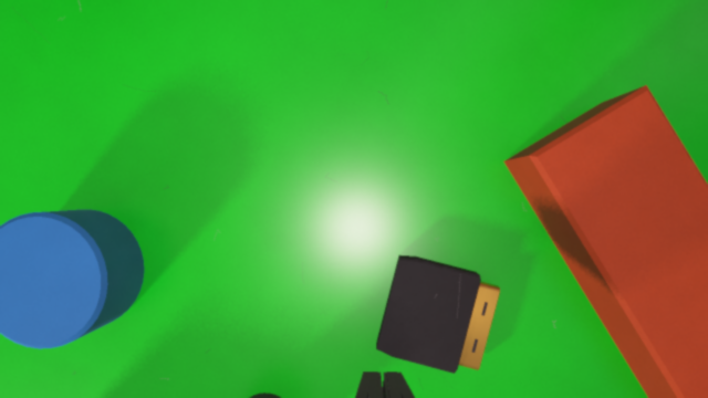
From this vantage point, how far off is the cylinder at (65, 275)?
5.8 inches
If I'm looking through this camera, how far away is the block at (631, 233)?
5.3 inches
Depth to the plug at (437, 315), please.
6.2 inches
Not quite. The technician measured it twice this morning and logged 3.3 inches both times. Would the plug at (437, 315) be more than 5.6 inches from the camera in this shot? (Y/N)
N
